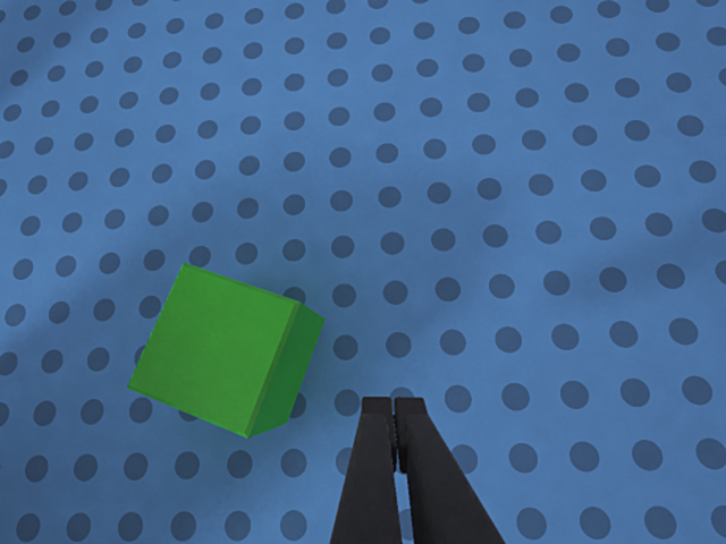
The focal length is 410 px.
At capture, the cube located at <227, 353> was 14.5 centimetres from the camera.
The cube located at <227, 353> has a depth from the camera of 14.5 centimetres.
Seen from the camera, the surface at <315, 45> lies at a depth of 23.3 centimetres.
